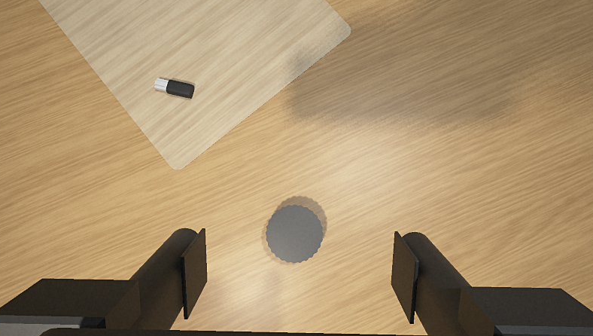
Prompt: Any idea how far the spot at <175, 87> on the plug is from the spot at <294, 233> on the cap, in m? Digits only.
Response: 0.216

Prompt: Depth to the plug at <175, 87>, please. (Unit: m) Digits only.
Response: 0.396

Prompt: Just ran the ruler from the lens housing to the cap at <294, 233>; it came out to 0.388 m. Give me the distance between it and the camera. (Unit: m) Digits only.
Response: 0.388

